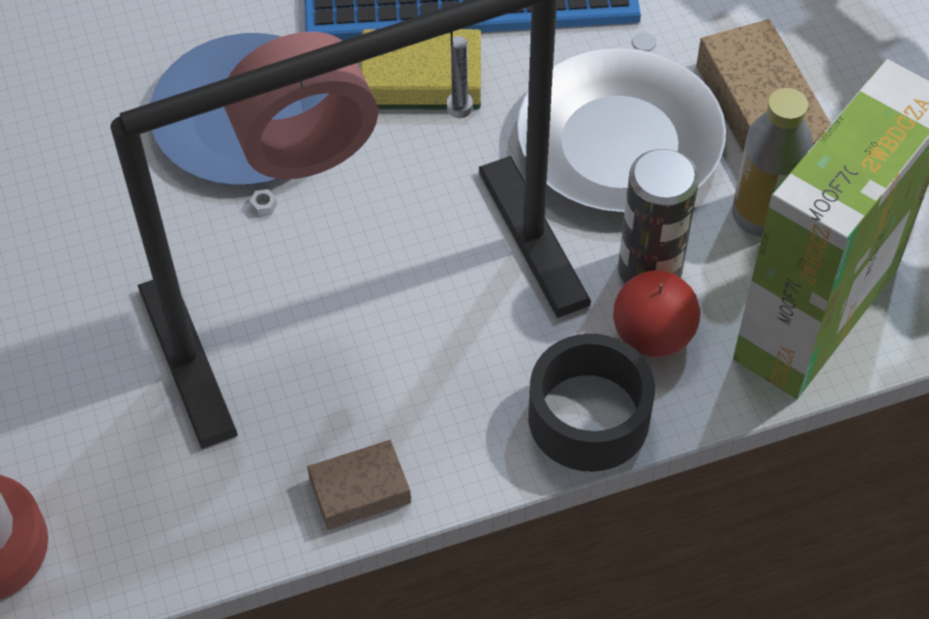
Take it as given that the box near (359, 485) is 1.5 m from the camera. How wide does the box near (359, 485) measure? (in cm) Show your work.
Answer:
Depth = 150.0 cm (your figure)
Edges: (316, 498), (402, 470)
Apparent size = sqrt((402 - 316)^2 + (498 - 470)^2) = 90 px
Focal length ≈ 1770 px
Actual size = depth * apparent size / focal length = 150.0 * 90 / 1770 = 7.6 cm
